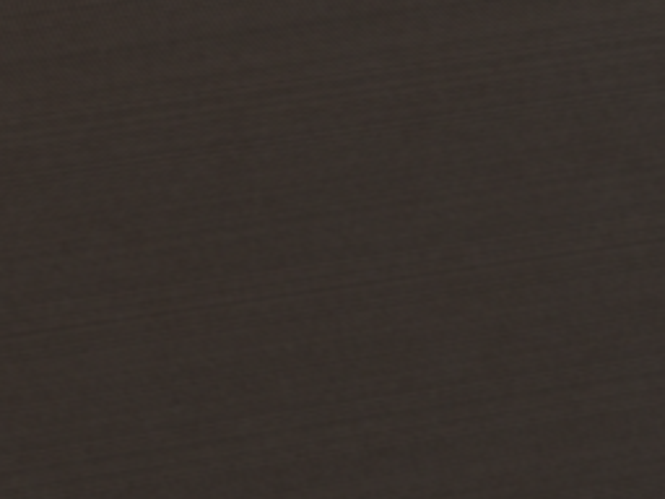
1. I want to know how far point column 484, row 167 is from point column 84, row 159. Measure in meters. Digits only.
0.28
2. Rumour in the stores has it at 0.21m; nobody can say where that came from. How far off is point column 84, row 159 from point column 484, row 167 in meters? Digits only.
0.28
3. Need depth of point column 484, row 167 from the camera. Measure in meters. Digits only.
2.13
